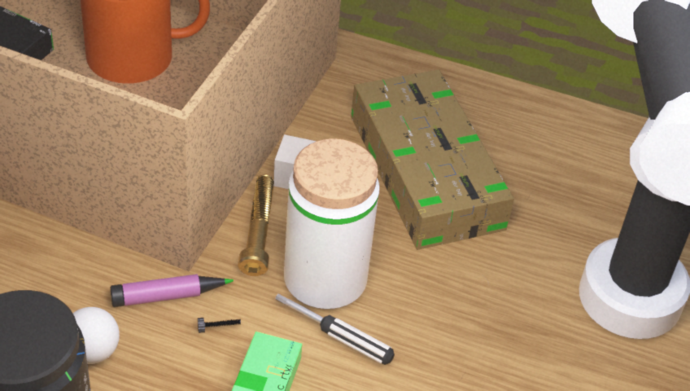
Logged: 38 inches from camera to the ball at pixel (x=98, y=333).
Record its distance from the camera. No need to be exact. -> 38 inches
